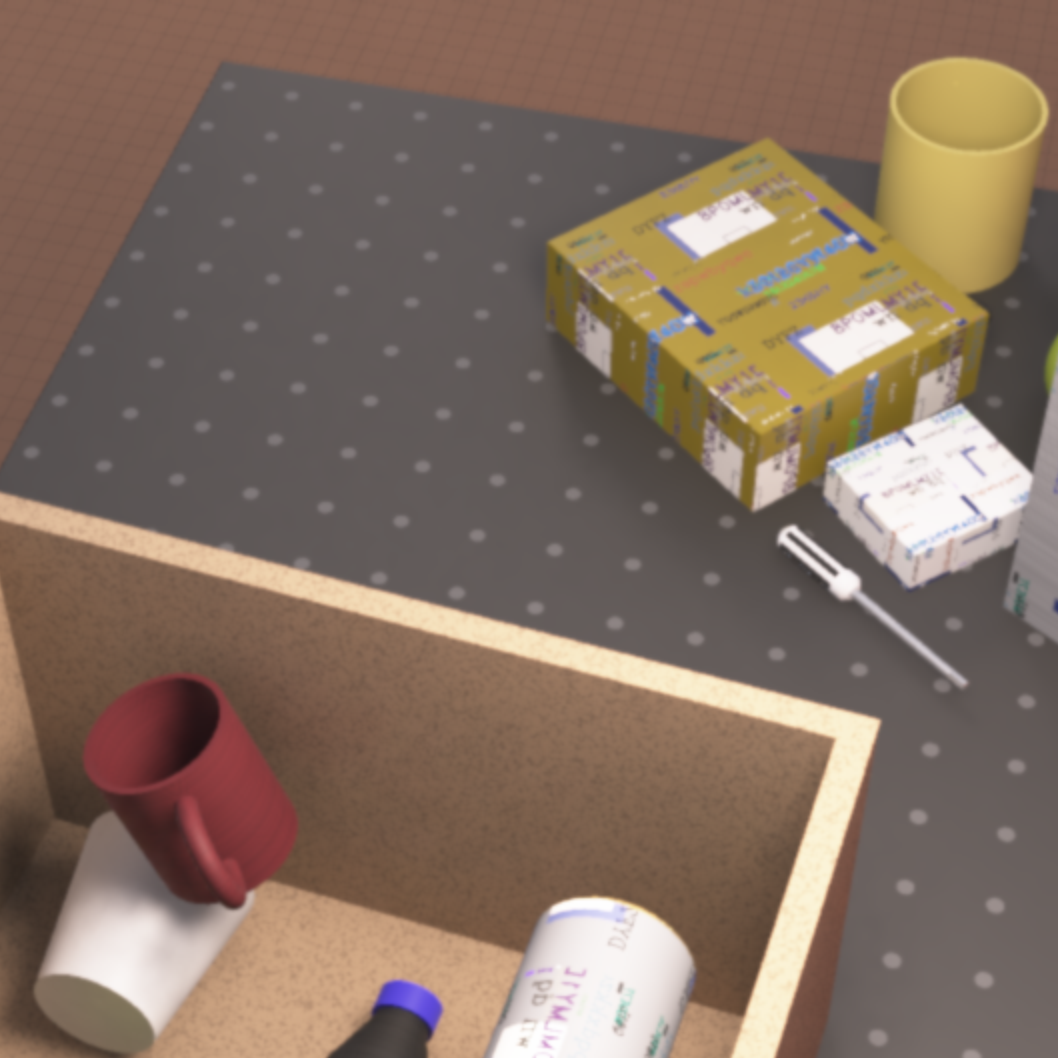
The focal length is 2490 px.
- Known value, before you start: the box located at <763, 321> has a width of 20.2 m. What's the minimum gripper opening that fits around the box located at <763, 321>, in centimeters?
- Roughly 20.2 cm. The 20.2 m figure must have the wrong number or unit.
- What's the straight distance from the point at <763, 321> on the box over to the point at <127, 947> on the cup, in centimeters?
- 51.8 cm
